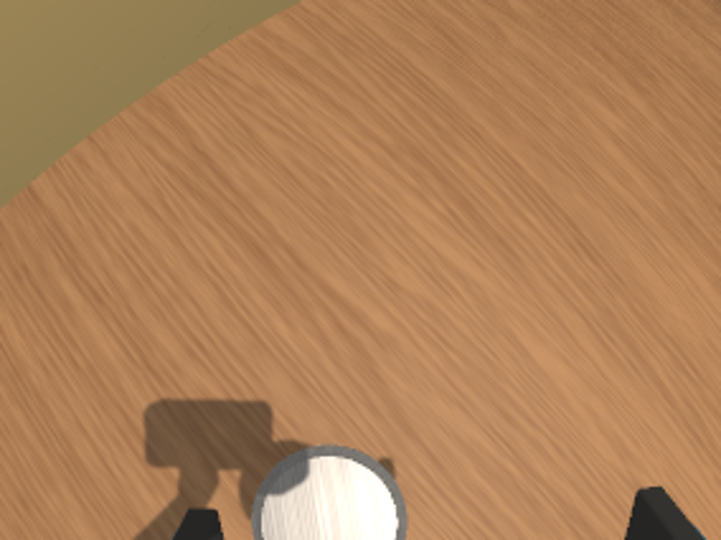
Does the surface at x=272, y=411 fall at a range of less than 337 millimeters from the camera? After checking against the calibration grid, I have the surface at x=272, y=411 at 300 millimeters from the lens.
yes

